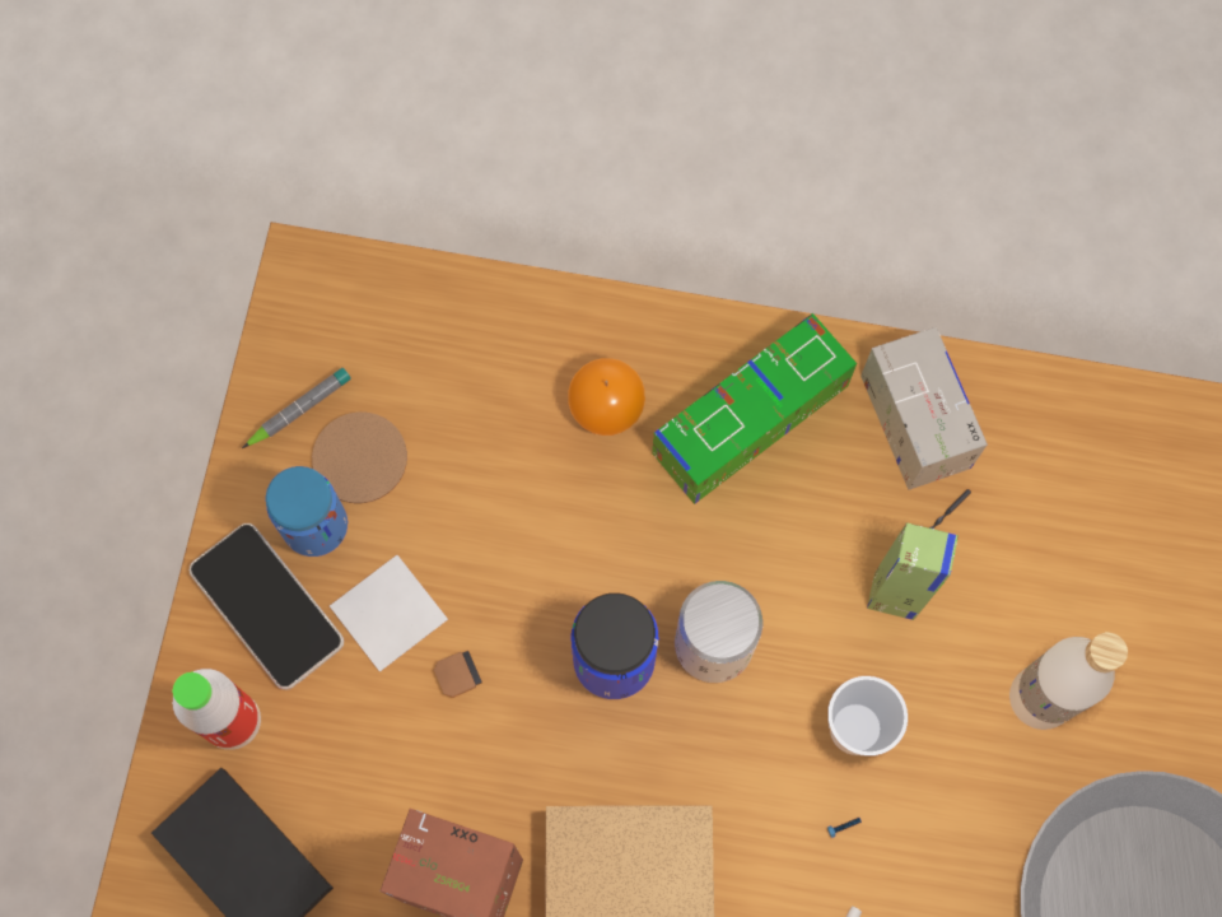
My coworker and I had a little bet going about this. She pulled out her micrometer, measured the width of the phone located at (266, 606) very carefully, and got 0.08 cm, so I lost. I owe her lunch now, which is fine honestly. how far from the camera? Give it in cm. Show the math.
0.08 cm can't be right, so I'll go by the picture.
Physical size ≈ 7.5 cm
Edge pixels: (234, 631), (298, 581)
Size in pixels = √((298 − 234)² + (631 − 581)²) = 81 px
Focal length ≈ 1780 px
Depth = focal length × physical size ÷ size in pixels = 1780 × 7.5 ÷ 81 = 164.8 cm
